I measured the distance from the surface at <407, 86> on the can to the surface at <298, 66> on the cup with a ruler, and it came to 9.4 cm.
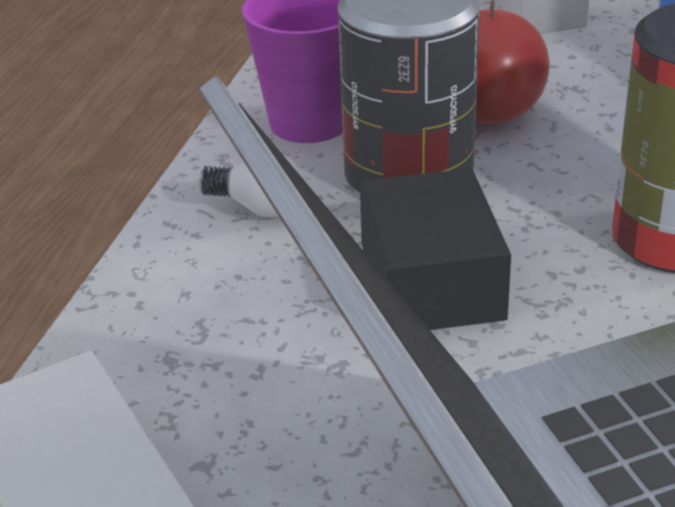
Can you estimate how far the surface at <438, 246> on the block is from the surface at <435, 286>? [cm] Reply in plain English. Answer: 1.9 cm
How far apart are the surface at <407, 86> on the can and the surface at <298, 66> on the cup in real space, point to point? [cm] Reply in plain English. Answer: You said it's 9.4 cm.
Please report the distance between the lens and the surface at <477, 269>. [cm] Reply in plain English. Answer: It's 57.4 cm away.
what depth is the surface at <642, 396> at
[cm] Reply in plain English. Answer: 53.2 cm.
